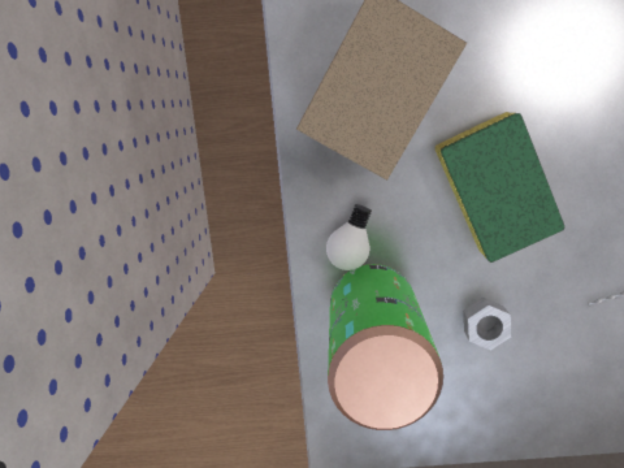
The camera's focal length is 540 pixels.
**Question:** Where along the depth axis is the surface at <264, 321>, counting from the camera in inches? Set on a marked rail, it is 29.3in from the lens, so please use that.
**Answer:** 29.3

